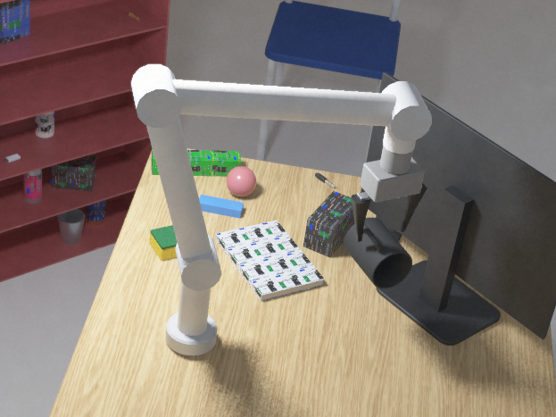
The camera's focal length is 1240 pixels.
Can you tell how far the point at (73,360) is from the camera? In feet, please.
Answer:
7.4 ft
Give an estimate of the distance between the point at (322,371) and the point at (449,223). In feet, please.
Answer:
1.2 ft
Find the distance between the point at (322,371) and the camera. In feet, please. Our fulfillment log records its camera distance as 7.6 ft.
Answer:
7.6 ft
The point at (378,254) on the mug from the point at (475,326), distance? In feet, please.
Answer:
1.1 ft
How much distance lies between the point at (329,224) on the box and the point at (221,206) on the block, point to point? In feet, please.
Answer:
0.8 ft
